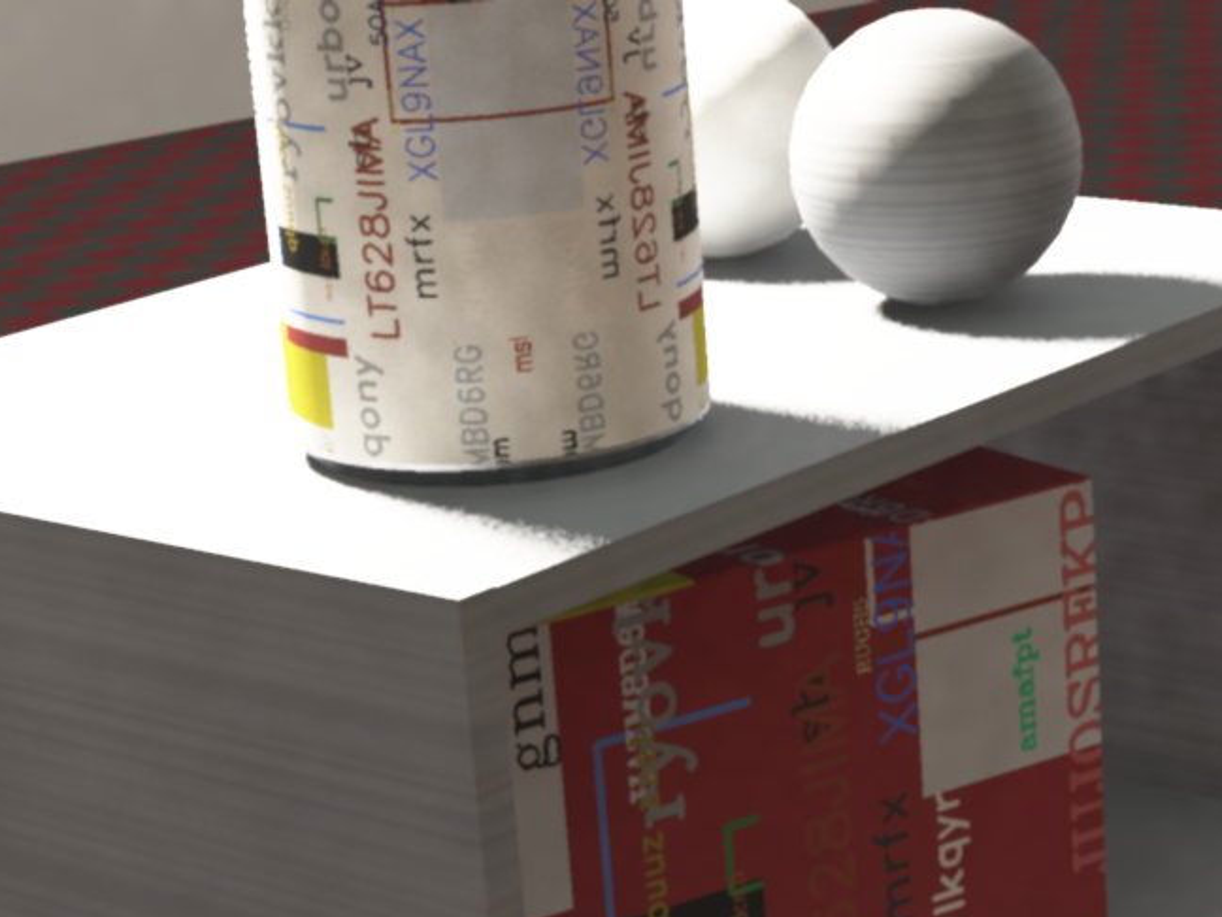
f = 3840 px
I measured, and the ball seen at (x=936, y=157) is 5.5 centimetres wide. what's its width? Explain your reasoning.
Physical span: about 5.5 cm, as given
No estimate is needed, so the answer is 5.5 cm.
